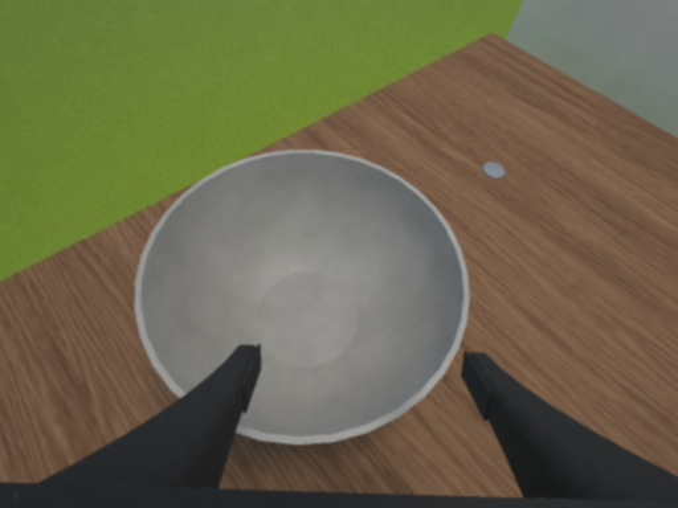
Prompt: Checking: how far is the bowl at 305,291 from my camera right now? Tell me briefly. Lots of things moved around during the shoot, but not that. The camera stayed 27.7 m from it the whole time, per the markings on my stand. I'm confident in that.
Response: Roughly 27.7 cm. The 27.7 m figure must have the wrong number or unit.

